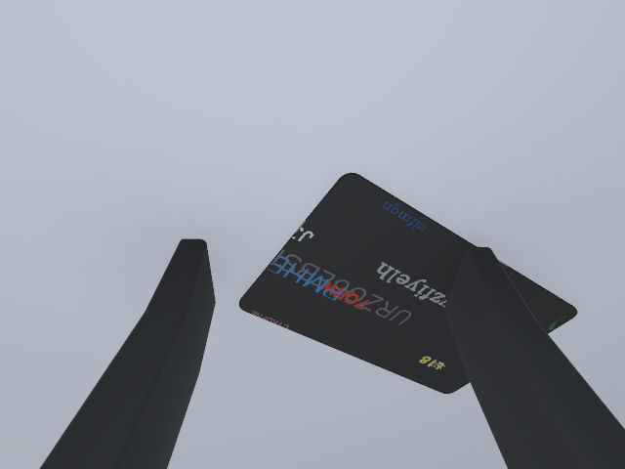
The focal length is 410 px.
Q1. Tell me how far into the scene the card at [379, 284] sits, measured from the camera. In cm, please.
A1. 11.4 centimetres

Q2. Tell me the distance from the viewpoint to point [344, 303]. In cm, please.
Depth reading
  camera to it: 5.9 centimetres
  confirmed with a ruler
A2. 5.9 centimetres

